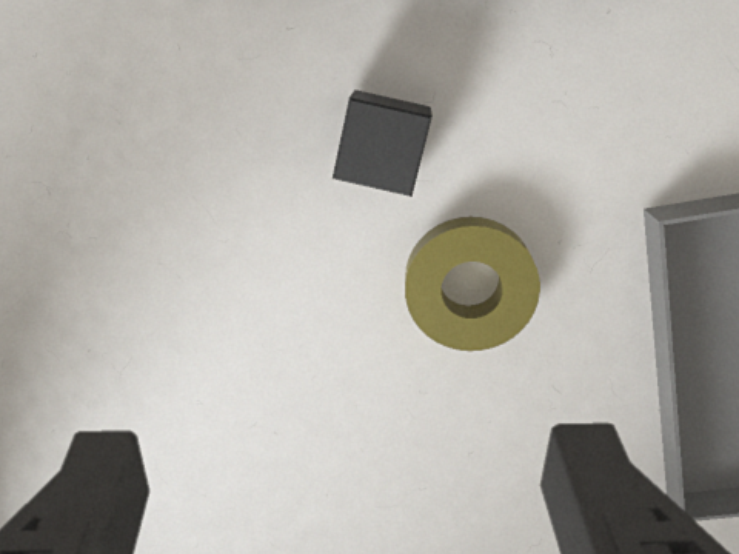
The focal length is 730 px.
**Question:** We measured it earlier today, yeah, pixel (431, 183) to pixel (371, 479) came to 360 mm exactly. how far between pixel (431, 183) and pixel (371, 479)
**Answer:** 360 mm

